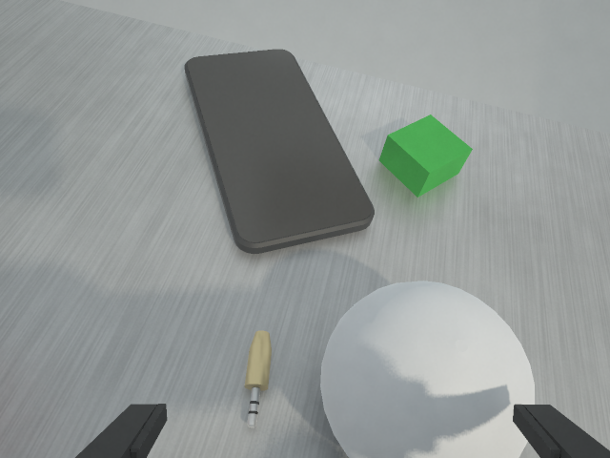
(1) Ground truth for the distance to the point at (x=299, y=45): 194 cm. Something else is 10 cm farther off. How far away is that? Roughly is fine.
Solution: 204 cm
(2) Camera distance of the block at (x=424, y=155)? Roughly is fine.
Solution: 23 cm
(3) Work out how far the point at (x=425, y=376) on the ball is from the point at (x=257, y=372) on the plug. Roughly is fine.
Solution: 7 cm
